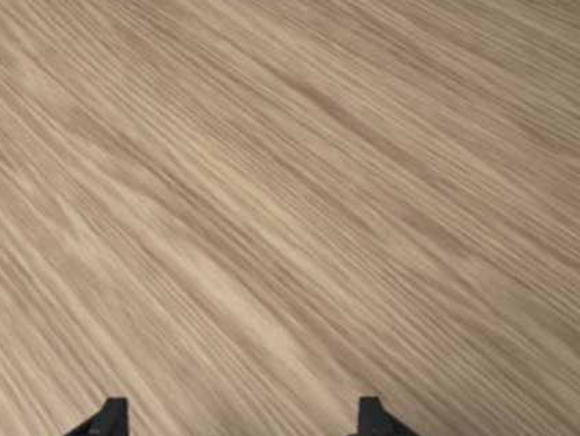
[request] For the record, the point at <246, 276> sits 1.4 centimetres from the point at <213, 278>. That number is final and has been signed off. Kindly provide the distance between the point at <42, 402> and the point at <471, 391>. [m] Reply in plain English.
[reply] 0.16 m
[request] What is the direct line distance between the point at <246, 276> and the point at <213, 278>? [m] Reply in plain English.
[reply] Straight line: 0.014 m.
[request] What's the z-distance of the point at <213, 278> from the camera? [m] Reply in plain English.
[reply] 0.187 m from the camera.
